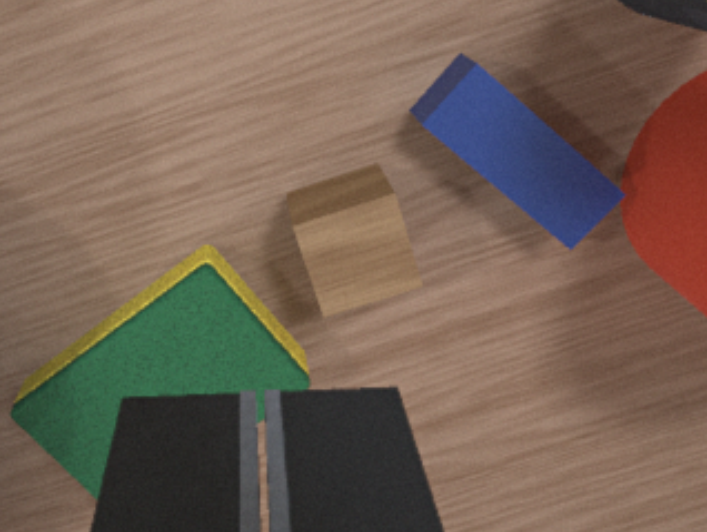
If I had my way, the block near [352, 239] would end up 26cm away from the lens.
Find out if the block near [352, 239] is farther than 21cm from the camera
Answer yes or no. yes
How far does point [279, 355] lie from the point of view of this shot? Close to 30cm.
